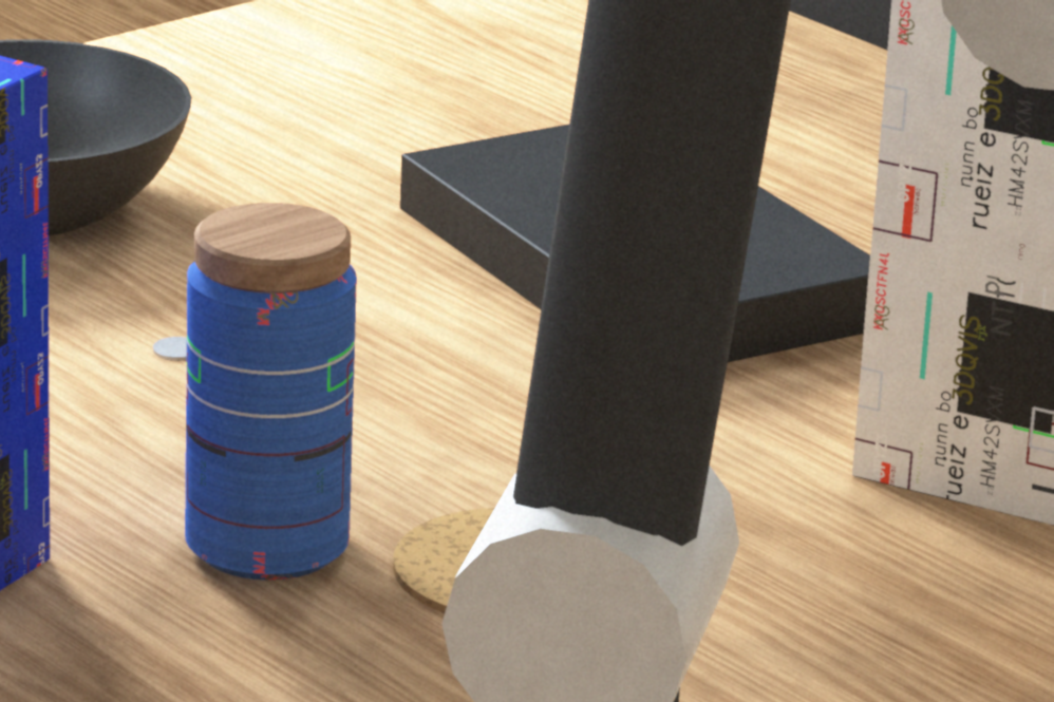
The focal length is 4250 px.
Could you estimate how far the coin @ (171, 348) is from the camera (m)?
around 2 m
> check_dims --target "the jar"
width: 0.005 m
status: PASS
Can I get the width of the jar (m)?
Roughly 0.07 m. The 0.005 m figure must have the wrong number or unit.
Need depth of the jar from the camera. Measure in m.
around 1.75 m
